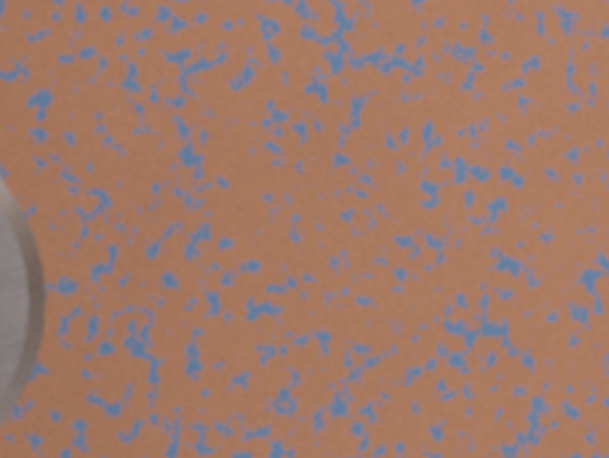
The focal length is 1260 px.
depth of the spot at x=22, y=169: 35 cm
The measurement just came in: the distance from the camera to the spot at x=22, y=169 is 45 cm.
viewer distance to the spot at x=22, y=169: 45 cm
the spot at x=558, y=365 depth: 53 cm
